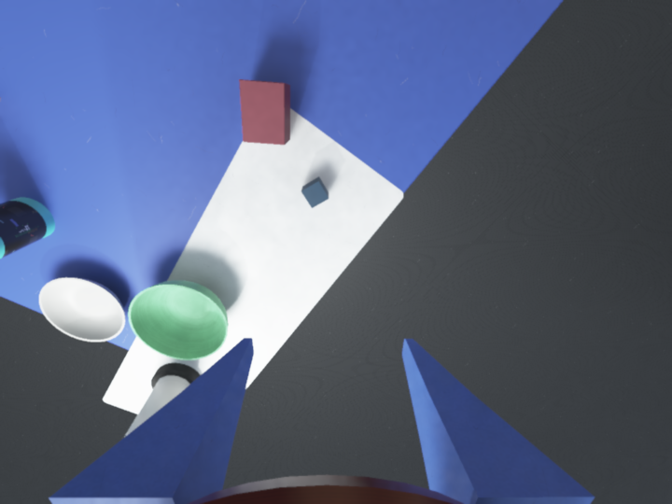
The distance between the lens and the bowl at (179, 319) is 522 millimeters.
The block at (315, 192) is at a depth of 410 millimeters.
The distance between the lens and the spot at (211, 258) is 482 millimeters.
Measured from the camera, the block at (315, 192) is 410 millimeters away.
